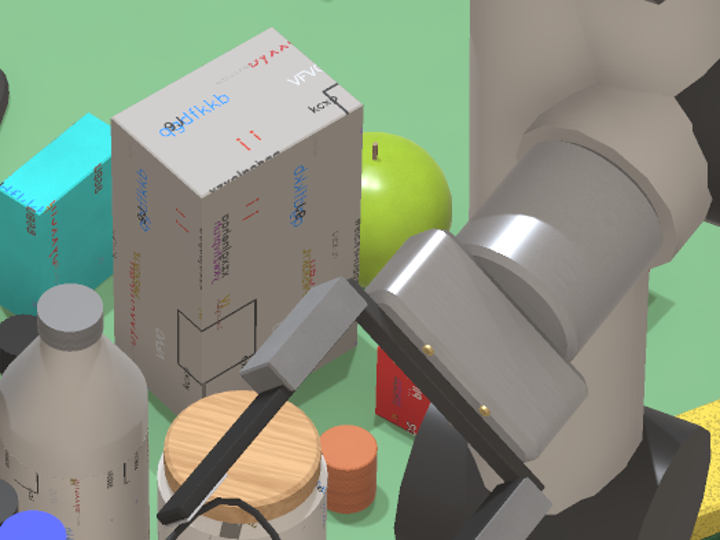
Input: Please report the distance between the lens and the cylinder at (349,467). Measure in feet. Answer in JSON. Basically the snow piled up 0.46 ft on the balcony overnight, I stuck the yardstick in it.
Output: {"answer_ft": 9.1}
